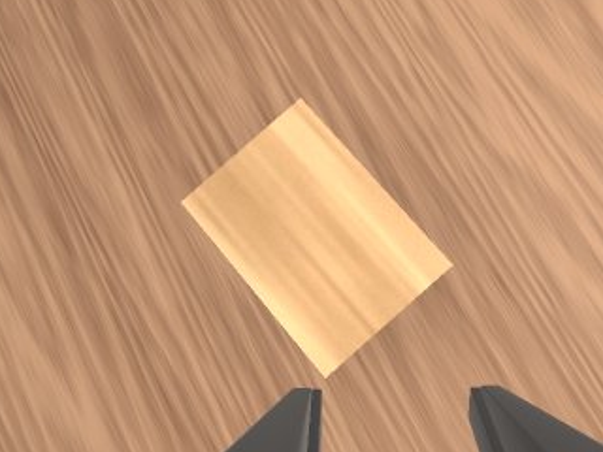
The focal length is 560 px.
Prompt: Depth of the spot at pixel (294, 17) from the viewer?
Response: approximately 19 centimetres

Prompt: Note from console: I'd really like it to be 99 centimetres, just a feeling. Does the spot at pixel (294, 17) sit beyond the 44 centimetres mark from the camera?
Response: no

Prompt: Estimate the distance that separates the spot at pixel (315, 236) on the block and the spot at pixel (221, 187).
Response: approximately 3 centimetres

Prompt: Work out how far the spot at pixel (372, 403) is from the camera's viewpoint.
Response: approximately 17 centimetres

